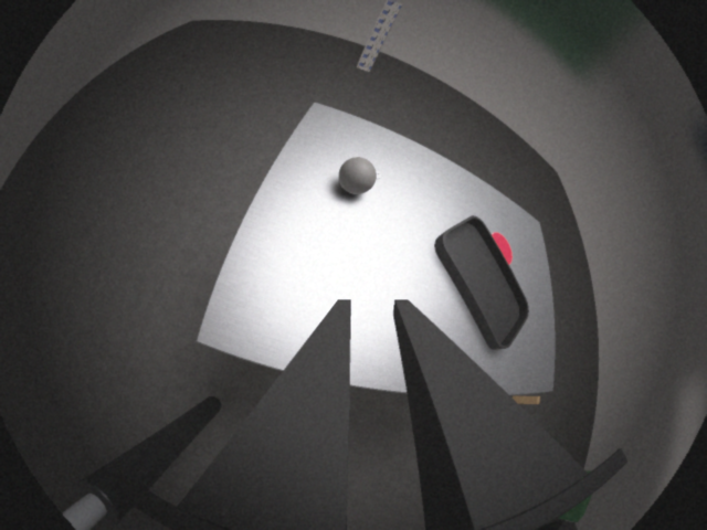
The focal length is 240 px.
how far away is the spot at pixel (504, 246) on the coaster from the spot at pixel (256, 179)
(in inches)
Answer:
Looks like 56.2 in.
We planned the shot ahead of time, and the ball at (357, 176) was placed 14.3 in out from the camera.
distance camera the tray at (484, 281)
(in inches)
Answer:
The depth is 17.8 in.
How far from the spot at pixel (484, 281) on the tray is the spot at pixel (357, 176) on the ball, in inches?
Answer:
I get 13.2 in.
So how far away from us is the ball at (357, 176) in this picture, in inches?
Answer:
I'll go with the given 14.3 in.
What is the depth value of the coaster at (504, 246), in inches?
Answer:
The camera is 20.3 in from the coaster at (504, 246).
